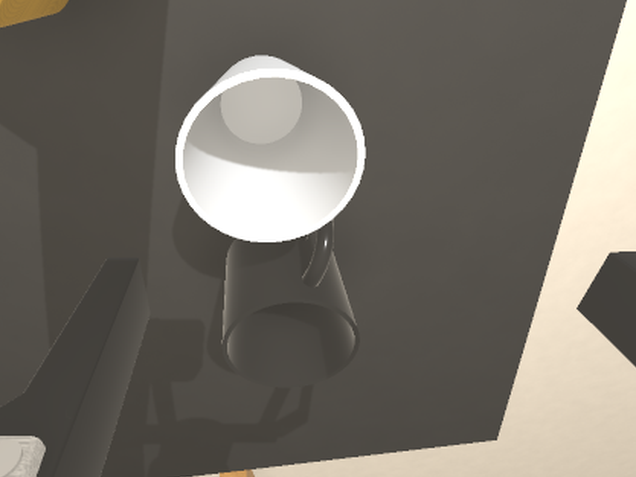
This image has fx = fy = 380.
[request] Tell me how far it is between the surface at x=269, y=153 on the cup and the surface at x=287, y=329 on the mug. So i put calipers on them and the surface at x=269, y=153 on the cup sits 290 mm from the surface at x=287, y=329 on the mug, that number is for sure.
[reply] 290 mm
